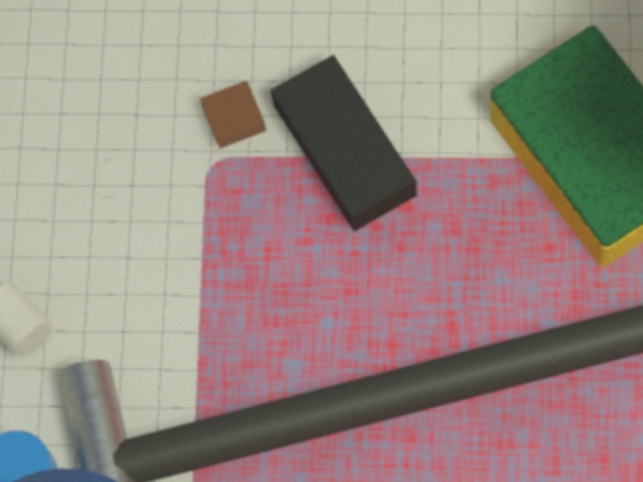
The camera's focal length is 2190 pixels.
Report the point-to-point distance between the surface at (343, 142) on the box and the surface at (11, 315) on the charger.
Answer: 19.6 centimeters
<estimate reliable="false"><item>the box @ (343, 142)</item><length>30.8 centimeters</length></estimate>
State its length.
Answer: 8.8 centimeters
